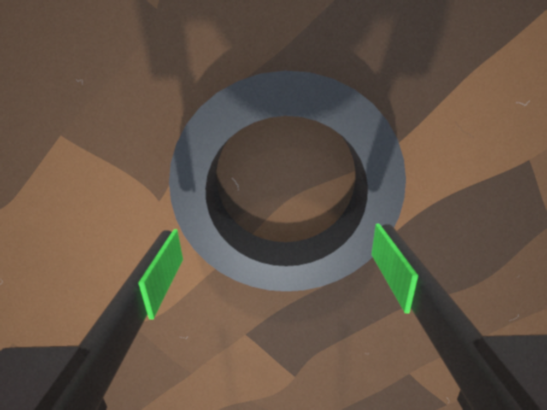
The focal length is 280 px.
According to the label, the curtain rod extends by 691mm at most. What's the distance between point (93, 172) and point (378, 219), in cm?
15.3cm.
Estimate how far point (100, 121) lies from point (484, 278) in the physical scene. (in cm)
24.1cm.
